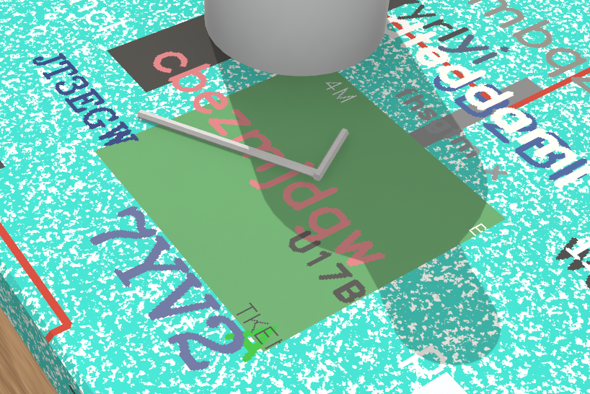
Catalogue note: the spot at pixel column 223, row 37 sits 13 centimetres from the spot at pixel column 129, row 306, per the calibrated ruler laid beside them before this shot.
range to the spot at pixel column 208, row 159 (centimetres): 38.3
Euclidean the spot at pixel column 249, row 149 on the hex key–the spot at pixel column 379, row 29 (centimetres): 8.1
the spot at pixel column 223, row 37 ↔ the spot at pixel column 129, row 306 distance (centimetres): 13
